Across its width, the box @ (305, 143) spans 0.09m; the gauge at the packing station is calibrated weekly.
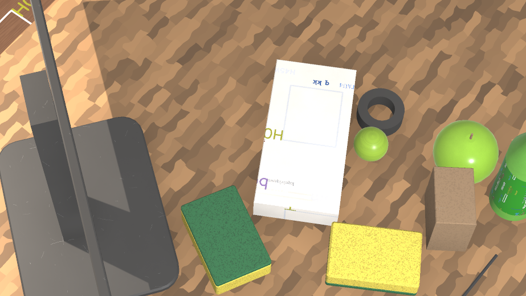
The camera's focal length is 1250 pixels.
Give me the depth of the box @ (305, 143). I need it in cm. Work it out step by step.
Physical size = 9.0 cm (your figure)
Opposite edges: (264, 137), (346, 148)
Size in the image = √((346 - 264)² + (148 - 137)²) = 83 px
Distance from the camera = focal length × physical size / size in the image = 1250 × 9.0 / 83 = 135.5 cm
